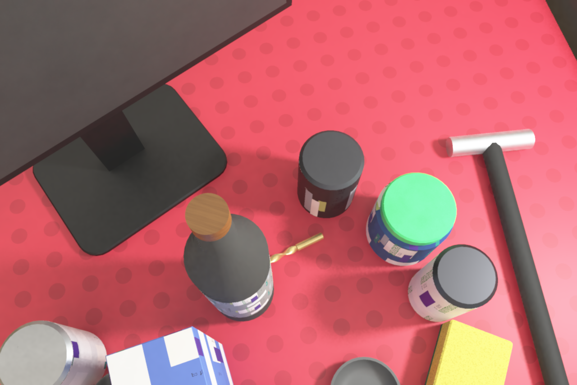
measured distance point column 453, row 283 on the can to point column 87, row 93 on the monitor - 415 mm.
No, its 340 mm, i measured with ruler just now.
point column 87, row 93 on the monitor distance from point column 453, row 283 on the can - 340 mm.
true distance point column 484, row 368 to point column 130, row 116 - 446 mm.
